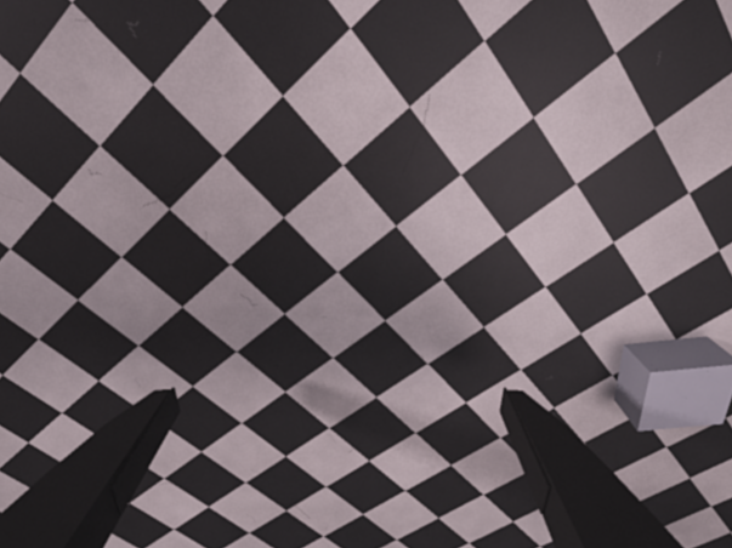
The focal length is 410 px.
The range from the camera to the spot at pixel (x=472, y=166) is 5 inches.
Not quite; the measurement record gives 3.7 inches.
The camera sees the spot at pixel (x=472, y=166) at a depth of 3.7 inches.
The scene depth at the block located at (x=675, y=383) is 4.2 inches.
